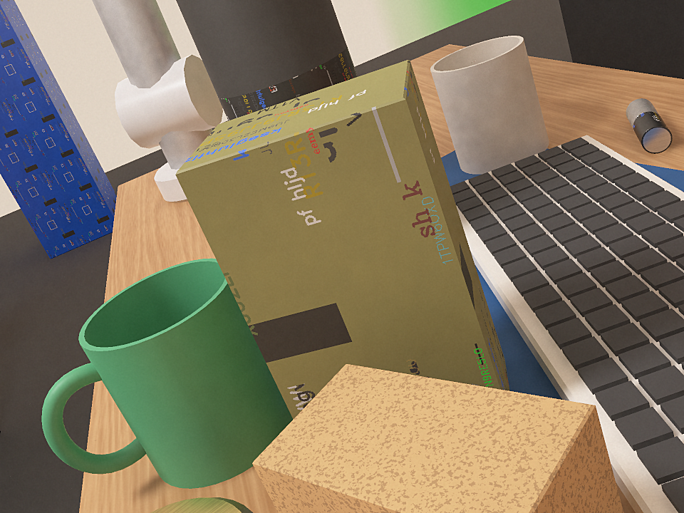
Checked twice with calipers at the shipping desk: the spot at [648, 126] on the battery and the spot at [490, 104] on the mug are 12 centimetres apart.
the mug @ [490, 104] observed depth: 58 centimetres
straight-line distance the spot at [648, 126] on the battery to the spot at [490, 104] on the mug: 12 centimetres
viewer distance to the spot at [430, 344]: 30 centimetres
